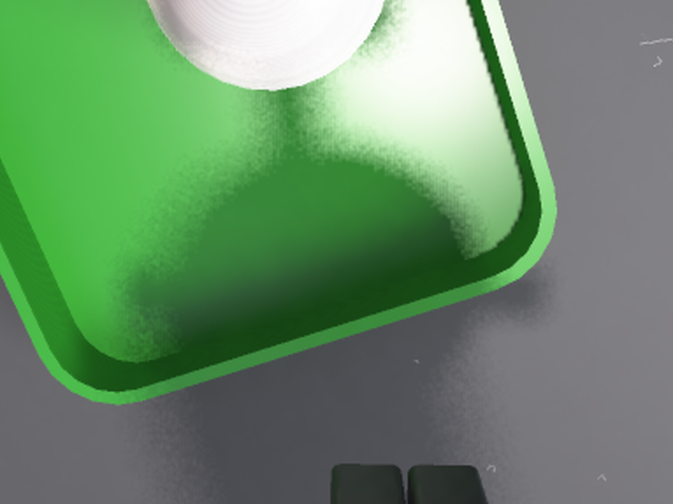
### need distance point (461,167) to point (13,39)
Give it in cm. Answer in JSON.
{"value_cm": 12.9}

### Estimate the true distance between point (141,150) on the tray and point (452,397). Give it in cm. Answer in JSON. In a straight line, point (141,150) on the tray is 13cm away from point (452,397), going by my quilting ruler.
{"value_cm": 13}

